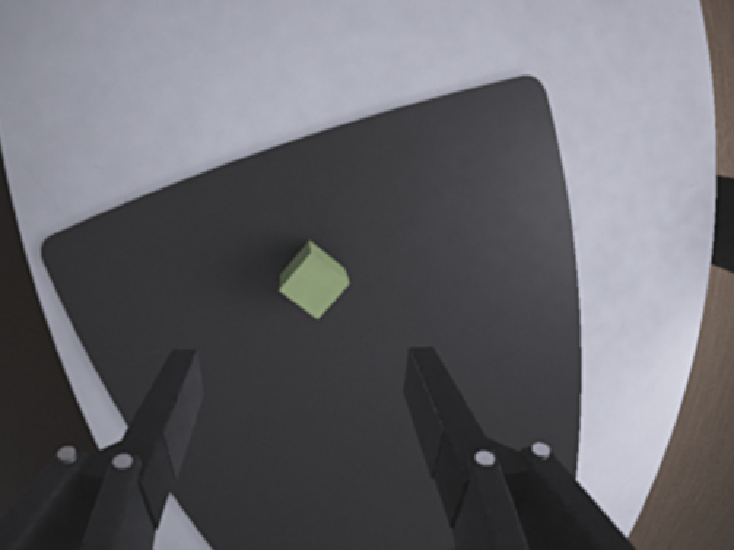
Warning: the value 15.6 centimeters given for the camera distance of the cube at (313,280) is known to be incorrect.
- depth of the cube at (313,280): 21.6 centimeters
